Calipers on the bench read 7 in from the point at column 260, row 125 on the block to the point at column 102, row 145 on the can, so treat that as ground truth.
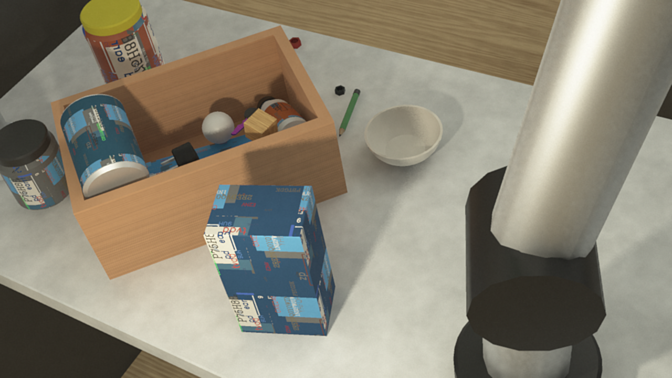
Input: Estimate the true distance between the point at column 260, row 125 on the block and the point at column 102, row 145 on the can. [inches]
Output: 7 in.
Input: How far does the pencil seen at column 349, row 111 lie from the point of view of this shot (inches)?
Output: About 45.3 in.
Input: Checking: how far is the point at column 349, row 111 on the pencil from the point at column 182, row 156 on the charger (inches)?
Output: About 9.5 in.
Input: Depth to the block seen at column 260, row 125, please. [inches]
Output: About 39.5 in.
